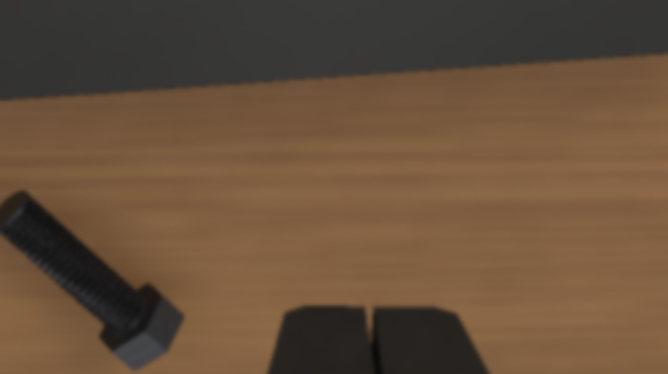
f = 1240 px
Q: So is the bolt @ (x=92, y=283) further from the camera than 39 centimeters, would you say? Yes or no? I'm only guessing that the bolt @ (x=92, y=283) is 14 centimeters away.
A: no
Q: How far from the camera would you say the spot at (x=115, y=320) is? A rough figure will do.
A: 25 centimeters
